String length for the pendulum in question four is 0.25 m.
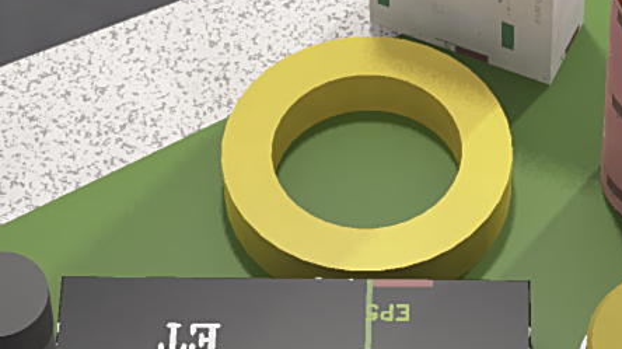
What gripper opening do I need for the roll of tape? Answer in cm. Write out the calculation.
Depth ≈ 138.8 cm
Endpoints: (221, 156), (510, 159)
Apparent span = √((510 − 221)² + (159 − 156)²) = 289 px
Focal length ≈ 3500 px
Actual span = depth × apparent span ÷ focal length = 138.8 × 289 ÷ 3500 = 11.5 cm
